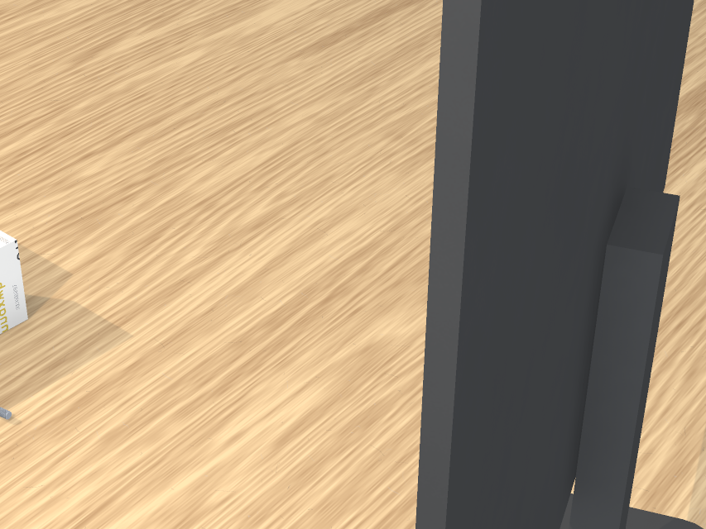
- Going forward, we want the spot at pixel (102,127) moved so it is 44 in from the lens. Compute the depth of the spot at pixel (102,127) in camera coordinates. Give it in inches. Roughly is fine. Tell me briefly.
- 52 in.
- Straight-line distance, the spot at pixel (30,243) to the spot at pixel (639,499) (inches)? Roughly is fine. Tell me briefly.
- They're about 21 in apart.
